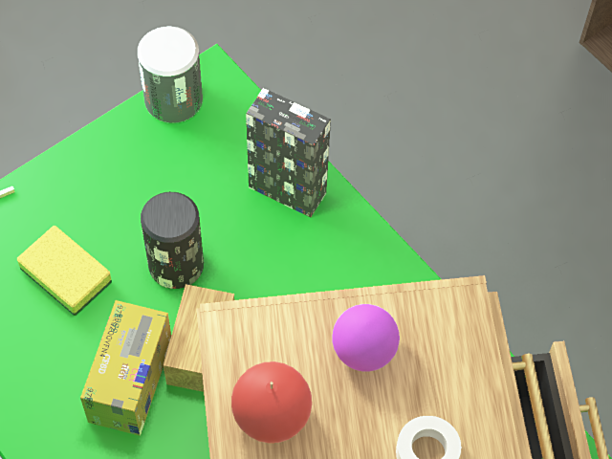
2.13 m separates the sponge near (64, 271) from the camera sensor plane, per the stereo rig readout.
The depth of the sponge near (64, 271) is 2.13 m.
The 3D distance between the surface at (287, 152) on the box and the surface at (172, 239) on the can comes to 0.22 m.
